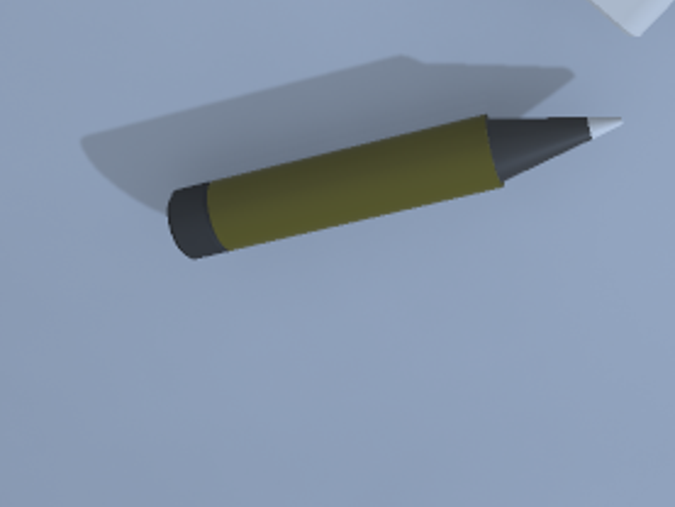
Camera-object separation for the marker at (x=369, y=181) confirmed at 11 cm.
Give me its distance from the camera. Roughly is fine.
11 cm
